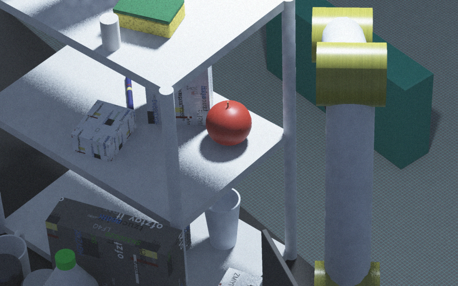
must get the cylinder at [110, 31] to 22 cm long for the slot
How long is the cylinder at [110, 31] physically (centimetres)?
~6 cm.
